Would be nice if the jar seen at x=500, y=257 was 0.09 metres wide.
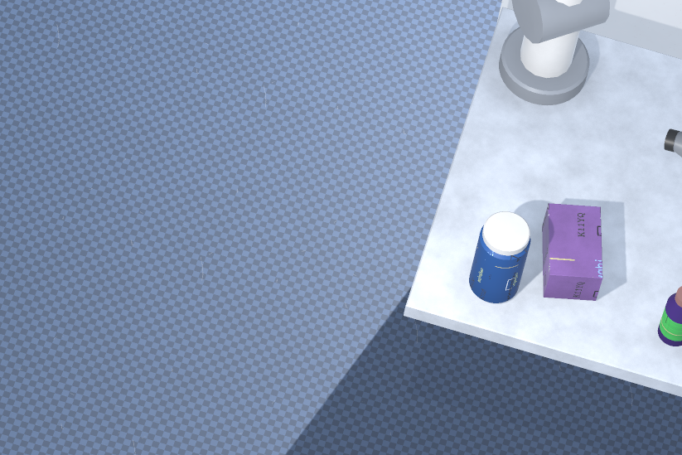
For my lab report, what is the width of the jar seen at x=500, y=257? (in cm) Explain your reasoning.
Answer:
Depth ≈ 478.7 cm
Edge pixels: (476, 251), (524, 263)
Span in pixels = √((524 − 476)² + (263 − 251)²) = 49 px
Focal length ≈ 3420 px
Real span = depth × span in pixels ÷ focal length = 478.7 × 49 ÷ 3420 = 6.9 cm
